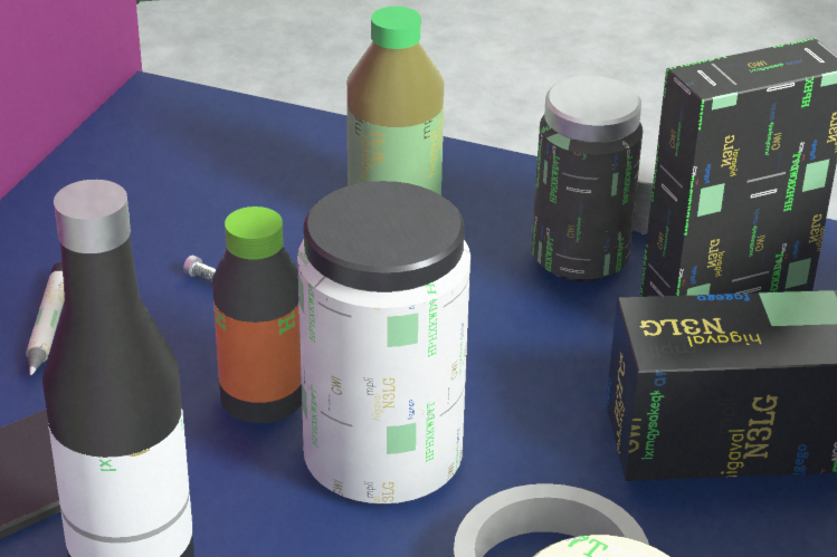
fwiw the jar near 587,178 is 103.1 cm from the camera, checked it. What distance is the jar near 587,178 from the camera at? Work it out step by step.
Depth ≈ 103.1 cm (your figure)
No estimate is needed, so the answer is 103.1 cm.
